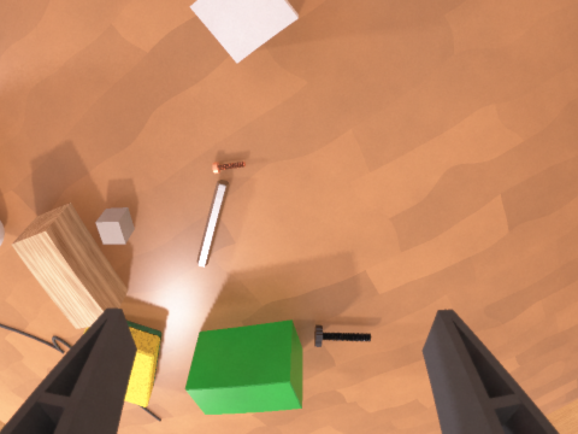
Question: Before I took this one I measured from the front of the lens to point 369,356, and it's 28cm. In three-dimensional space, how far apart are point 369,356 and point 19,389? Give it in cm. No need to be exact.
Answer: 40cm

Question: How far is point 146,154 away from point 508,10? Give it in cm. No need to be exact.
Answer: 20cm

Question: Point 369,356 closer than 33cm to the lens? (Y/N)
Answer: Y

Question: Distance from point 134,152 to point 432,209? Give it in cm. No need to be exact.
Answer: 17cm

